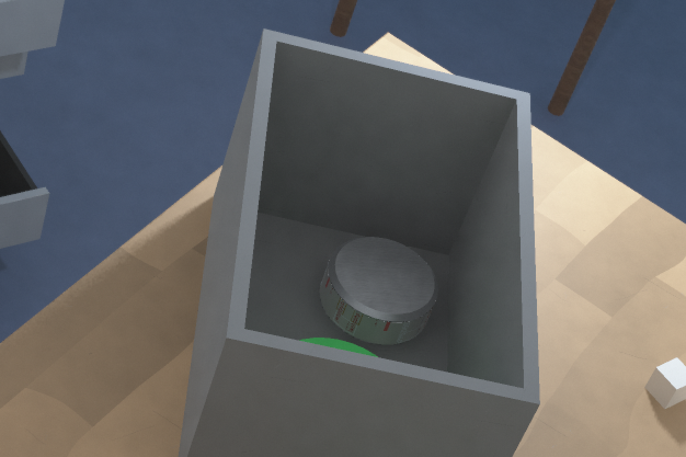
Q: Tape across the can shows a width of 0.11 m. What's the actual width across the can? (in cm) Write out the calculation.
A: Real size = 11.0 cm (your figure)
So the width is 11.0 cm.
